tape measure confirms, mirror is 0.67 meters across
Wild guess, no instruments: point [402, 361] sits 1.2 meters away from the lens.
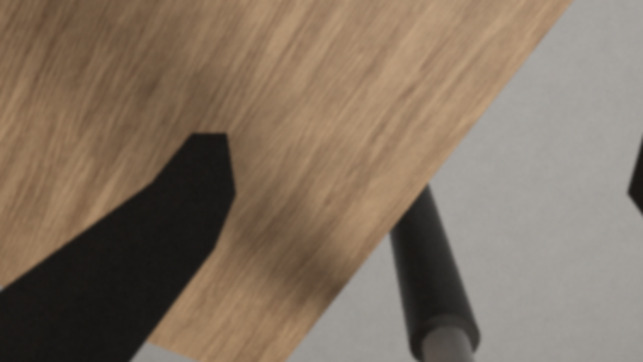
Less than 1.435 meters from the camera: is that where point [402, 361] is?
No.
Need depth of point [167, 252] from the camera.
Around 0.104 meters.
